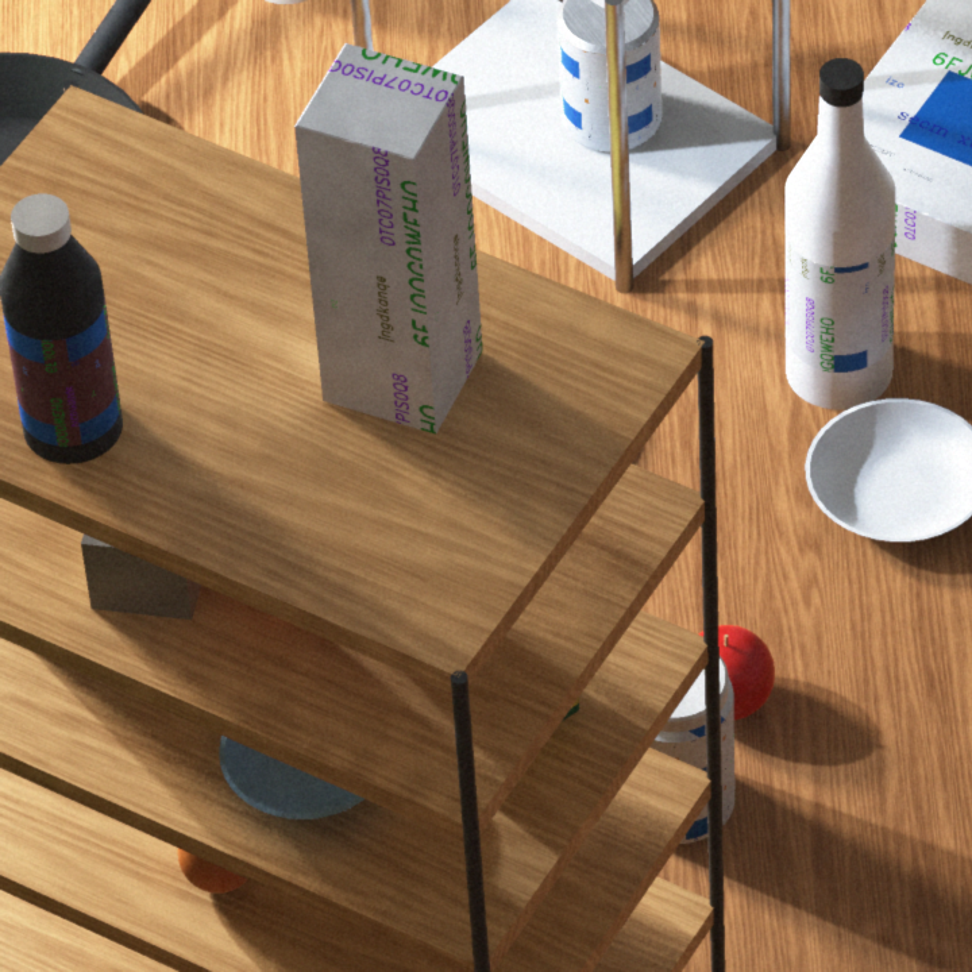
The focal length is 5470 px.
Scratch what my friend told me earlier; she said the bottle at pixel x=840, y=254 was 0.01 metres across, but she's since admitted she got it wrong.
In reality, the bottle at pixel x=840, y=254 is 0.07 metres wide.
